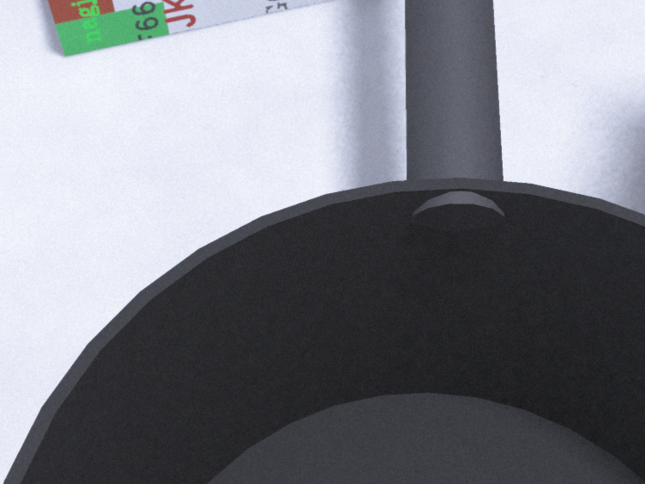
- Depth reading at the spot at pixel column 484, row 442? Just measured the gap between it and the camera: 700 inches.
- 700 inches can't be right. It looks like about 10.6 inches.
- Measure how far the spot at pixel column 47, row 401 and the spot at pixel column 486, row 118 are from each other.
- roughly 4.4 inches
